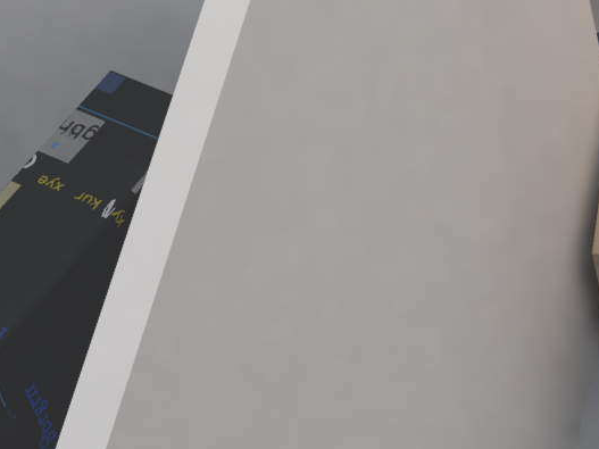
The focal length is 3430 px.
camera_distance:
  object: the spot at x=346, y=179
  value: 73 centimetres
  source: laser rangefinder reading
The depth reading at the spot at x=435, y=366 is 80.3 centimetres.
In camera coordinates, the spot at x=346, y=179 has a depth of 73 centimetres.
